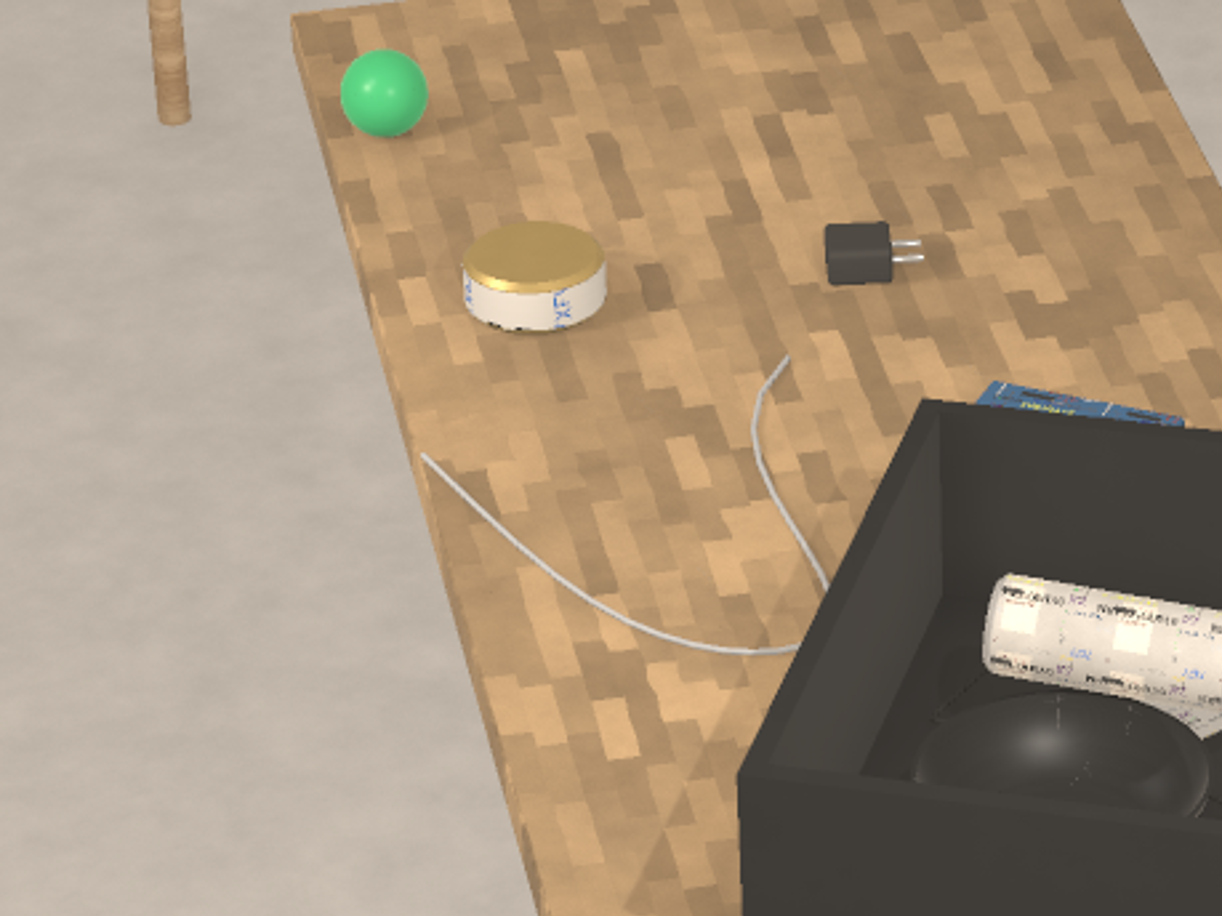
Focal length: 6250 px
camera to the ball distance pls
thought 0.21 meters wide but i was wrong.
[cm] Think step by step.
True span ≈ 5.2 cm
Endpoints: (347, 110), (421, 73)
Span in pixels = √((421 − 347)² + (110 − 73)²) = 83 px
Distance = focal length × true span ÷ span in pixels = 6250 × 5.2 ÷ 83 = 391.6 cm
